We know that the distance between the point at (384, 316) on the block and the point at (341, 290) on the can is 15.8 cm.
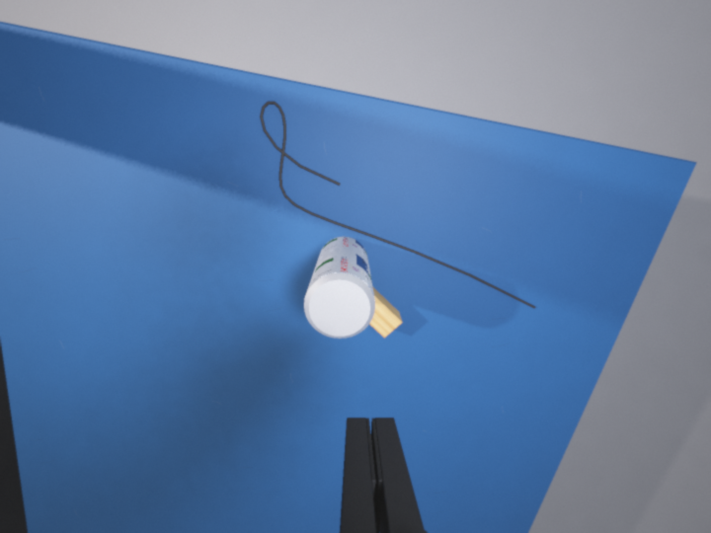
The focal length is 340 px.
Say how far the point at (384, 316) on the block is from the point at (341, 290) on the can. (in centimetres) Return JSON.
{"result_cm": 15.8}
